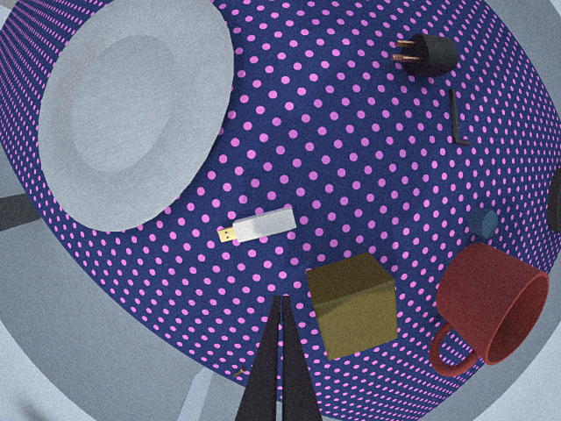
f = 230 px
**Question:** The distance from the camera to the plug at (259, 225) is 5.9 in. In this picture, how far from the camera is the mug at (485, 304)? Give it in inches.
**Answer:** 4.3 in

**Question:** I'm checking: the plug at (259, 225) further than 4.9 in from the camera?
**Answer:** yes

